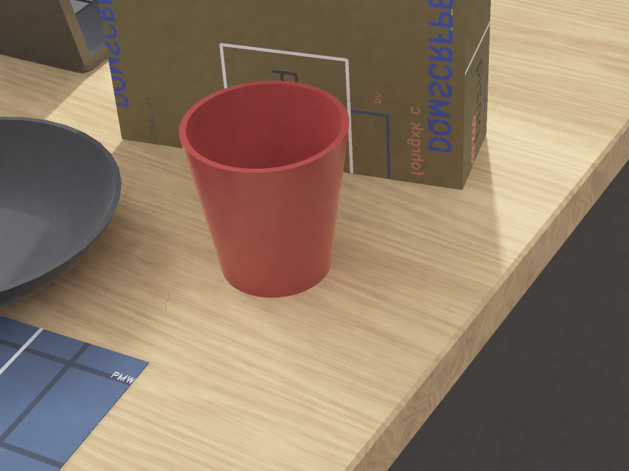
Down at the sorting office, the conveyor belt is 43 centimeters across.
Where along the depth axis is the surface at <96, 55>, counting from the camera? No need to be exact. approx. 79 centimeters
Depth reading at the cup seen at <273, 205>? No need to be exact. approx. 57 centimeters
